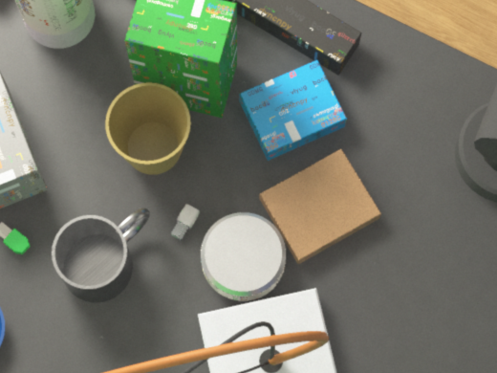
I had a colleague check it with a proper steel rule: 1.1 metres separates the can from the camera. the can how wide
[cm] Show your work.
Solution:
Distance from the camera ≈ 110.0 cm (your figure)
Edge pixels: (201, 256), (285, 256)
Apparent size = 285 − 201 = 84 px
Focal length ≈ 1400 px
Actual size = distance from the camera × apparent size ÷ focal length = 110.0 × 84 ÷ 1400 = 6.6 cm
